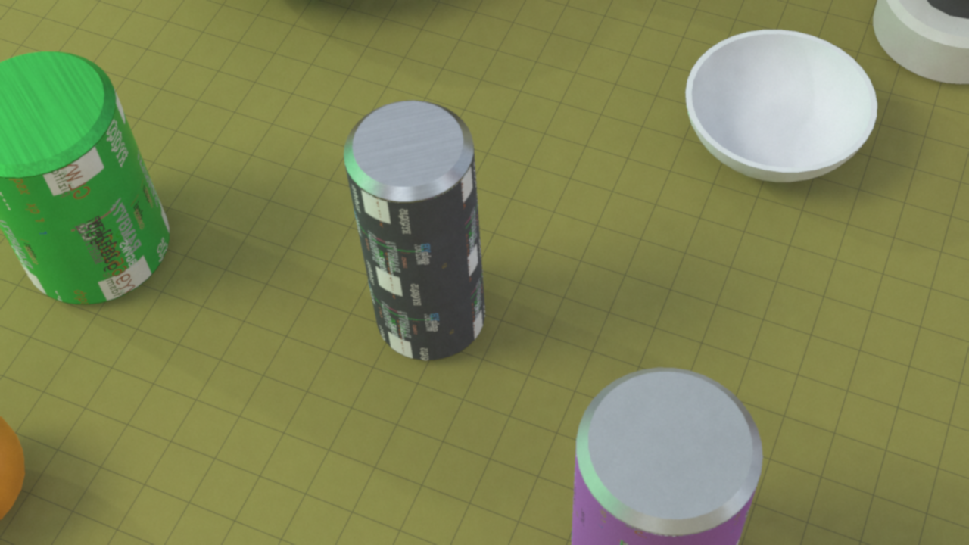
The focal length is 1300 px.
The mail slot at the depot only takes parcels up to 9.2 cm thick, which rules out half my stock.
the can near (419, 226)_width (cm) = 5.1
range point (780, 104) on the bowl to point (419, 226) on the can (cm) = 26.2
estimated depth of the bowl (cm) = 70.1
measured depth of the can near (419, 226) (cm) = 53.1
